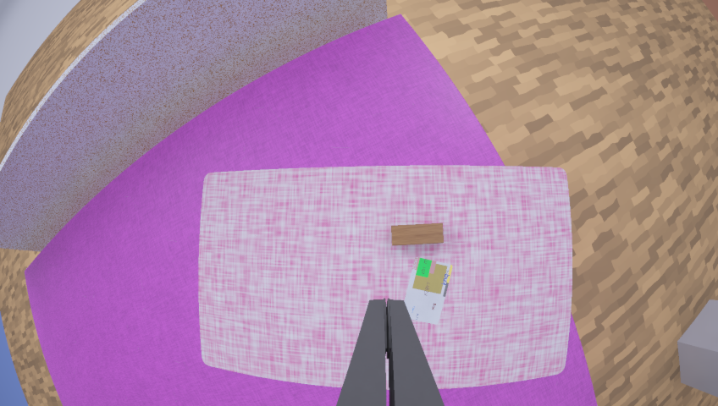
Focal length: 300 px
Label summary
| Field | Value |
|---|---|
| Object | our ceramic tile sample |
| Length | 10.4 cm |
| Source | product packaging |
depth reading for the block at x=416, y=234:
38.8 cm
